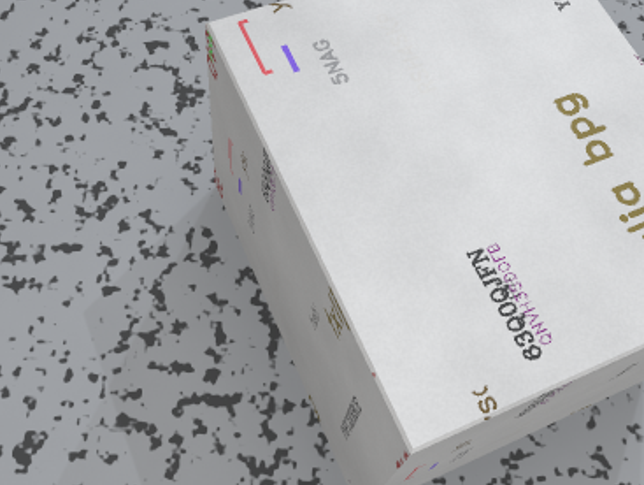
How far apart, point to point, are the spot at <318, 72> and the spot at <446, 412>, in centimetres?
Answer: Around 8.9 cm.
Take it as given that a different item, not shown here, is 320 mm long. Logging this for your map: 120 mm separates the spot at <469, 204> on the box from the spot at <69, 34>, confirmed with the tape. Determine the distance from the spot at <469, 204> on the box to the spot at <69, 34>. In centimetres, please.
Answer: The stated value is 12 cm.
